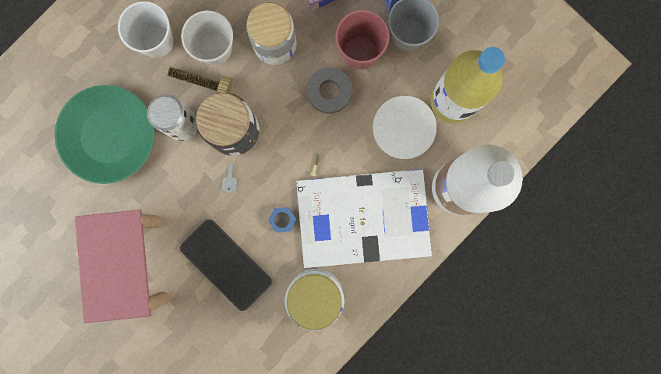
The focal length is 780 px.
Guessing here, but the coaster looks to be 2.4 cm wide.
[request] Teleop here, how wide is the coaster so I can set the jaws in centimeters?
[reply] Looks like 10.1 cm.
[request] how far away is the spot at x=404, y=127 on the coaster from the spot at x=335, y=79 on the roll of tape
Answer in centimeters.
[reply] Approximately 13.5 cm.
